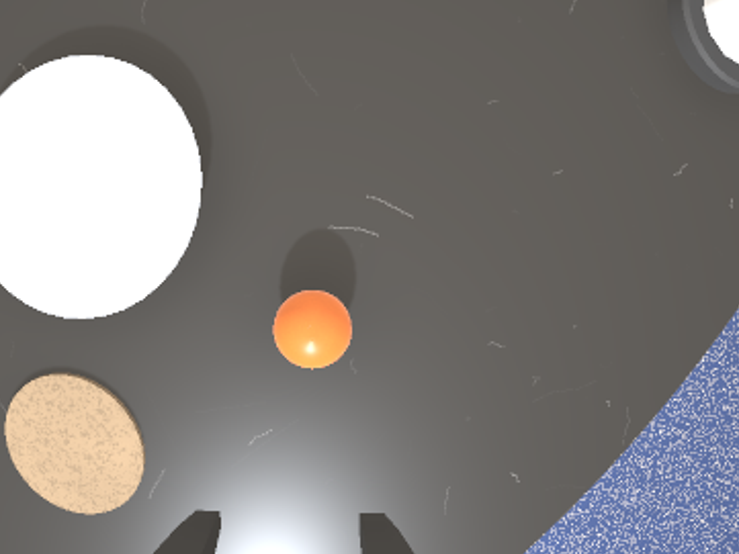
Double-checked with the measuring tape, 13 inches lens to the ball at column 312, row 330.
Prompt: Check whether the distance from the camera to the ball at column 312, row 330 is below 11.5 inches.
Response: no

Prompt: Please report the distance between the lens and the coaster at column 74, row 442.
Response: approximately 14.6 inches

